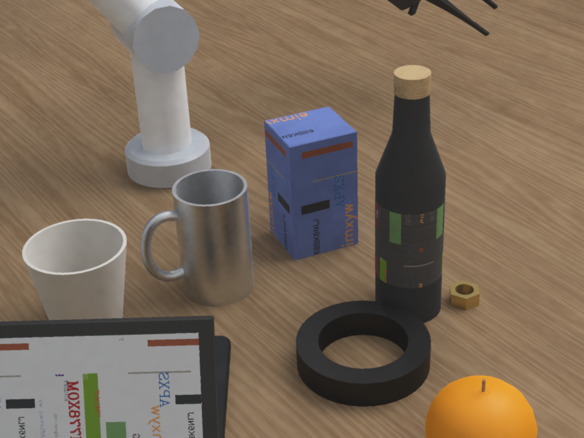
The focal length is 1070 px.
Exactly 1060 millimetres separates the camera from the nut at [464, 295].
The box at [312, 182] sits 1112 millimetres from the camera.
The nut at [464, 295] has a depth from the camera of 1060 millimetres.
